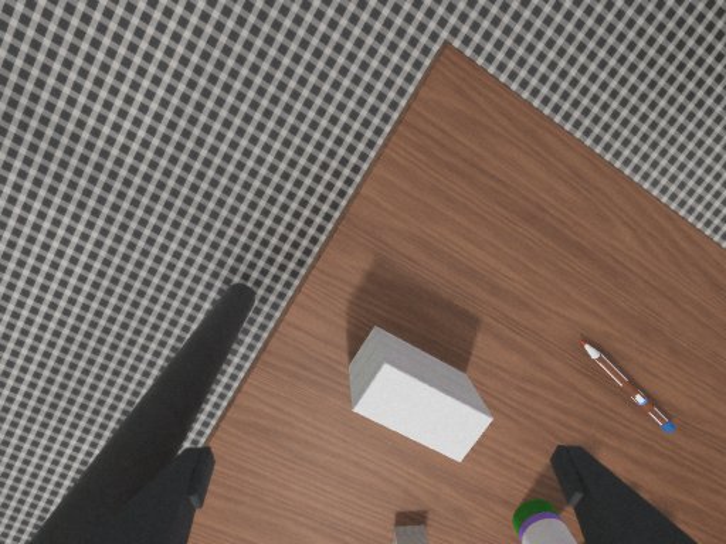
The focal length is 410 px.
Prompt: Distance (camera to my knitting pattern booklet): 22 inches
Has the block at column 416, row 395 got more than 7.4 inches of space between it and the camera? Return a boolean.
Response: True

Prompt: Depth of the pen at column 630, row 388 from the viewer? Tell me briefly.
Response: The pen at column 630, row 388 sits about 14.2 inches away.

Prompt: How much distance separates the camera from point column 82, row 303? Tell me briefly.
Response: Looks like 45.1 inches.

